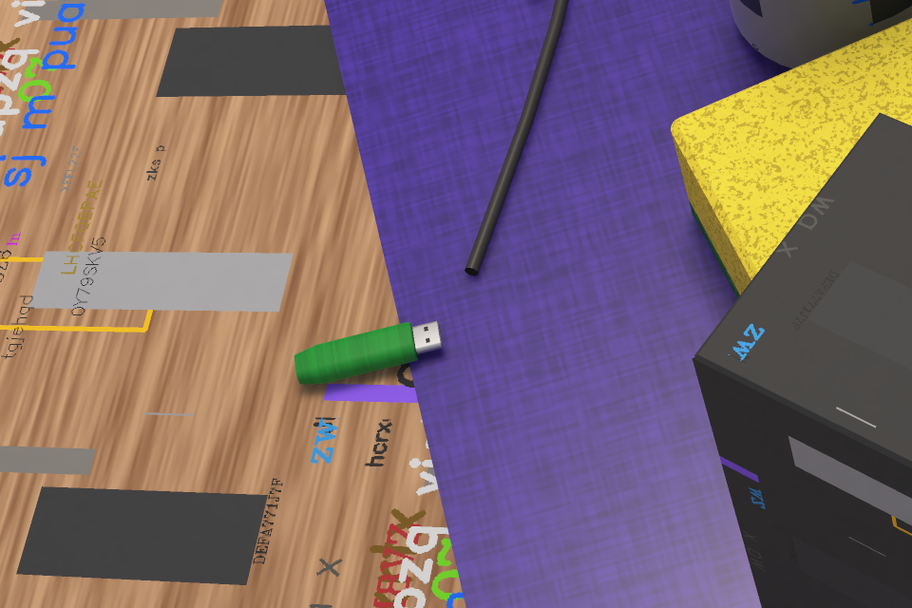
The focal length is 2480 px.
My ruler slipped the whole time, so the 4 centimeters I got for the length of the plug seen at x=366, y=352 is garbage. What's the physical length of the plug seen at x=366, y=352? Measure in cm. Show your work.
Distance from the camera ~ 63.4 cm
Opposite edges: (295, 370), (440, 334)
Size in pixels = sqrt((440 - 295)**2 + (370 - 334)**2) = 149 px
Physical size = distance from the camera * size in pixels / focal length = 63.4 * 149 / 2480 = 3.8 cm
